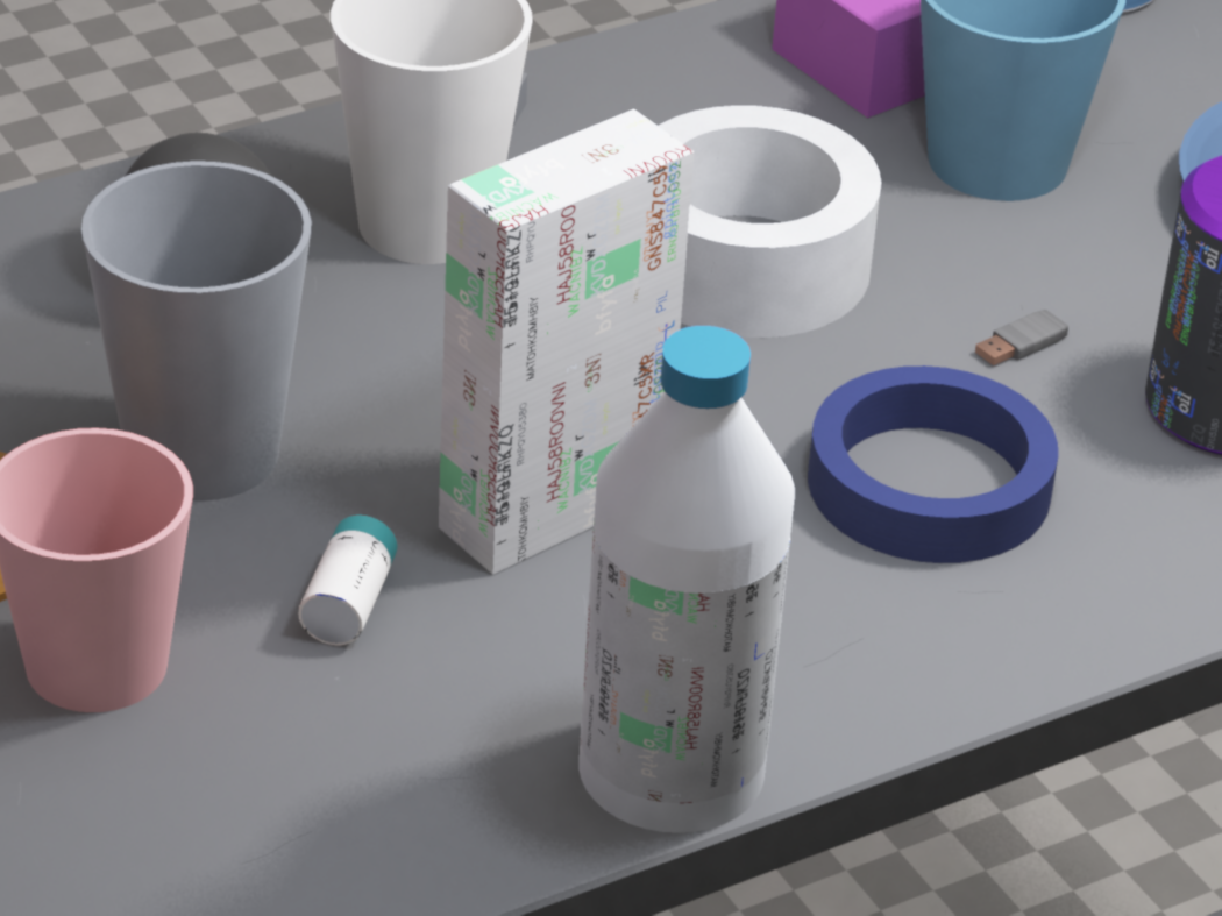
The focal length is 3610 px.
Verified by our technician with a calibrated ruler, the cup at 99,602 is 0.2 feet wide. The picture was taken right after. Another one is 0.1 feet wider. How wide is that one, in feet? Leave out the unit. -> 0.3
